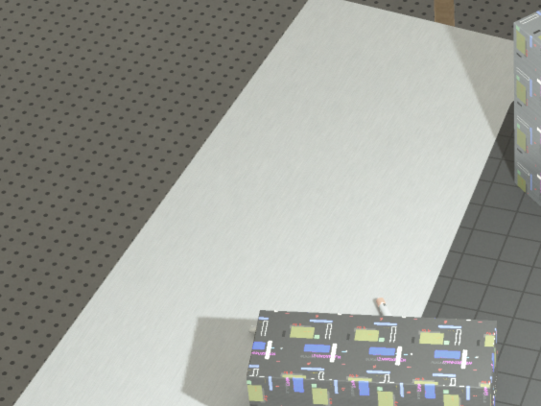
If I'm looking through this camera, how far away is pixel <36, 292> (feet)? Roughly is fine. 10ft
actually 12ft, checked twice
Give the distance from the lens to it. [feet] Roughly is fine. 12ft
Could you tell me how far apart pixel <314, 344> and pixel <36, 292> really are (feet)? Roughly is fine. 5ft
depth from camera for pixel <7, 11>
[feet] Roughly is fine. 14ft
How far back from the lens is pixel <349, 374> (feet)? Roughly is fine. 8ft
